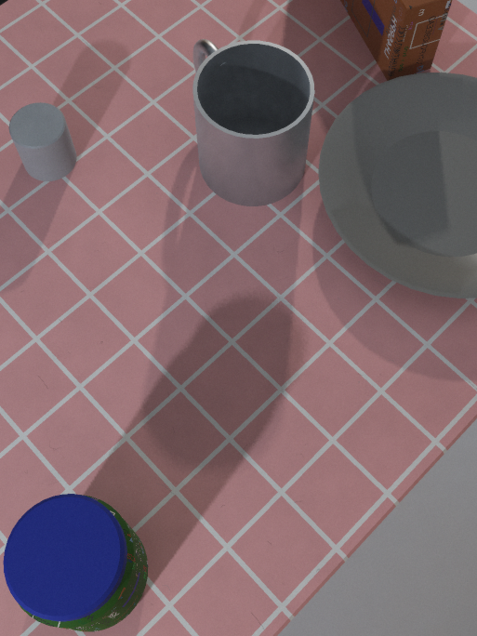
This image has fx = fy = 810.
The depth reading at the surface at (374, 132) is 634 mm.
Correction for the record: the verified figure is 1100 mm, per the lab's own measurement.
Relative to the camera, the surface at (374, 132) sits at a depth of 1100 mm.
